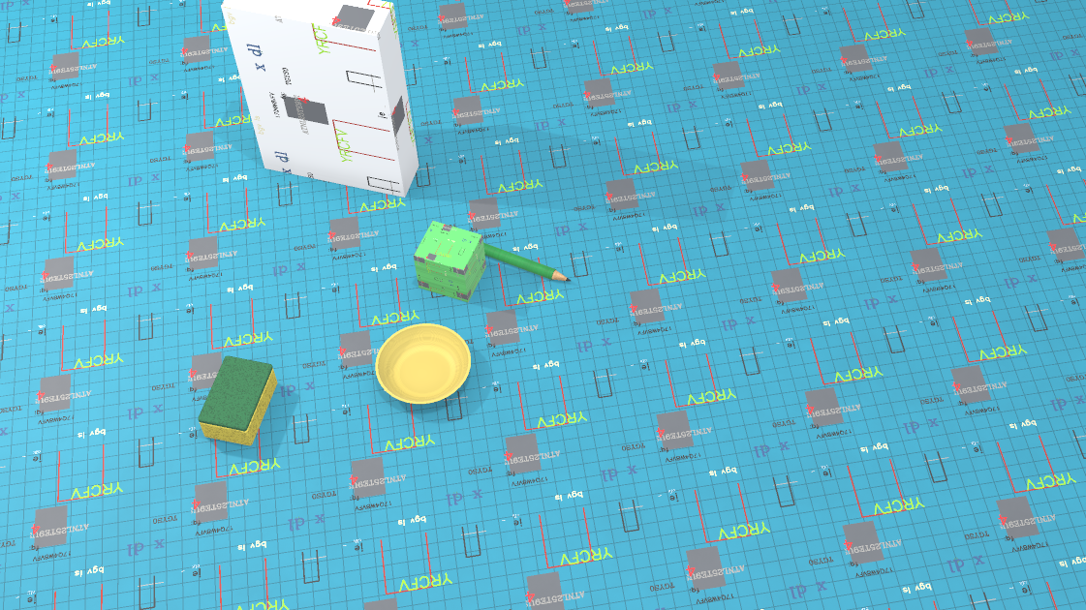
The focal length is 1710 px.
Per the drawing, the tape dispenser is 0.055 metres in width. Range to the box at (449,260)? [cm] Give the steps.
Physical span ≈ 8.8 cm
Edges: (416, 251), (484, 271)
Apparent span = sqrt((484 - 416)^2 + (271 - 251)^2) = 71 px
Depth = focal length * physical span / apparent span = 1710 * 8.8 / 71 = 211.9 cm
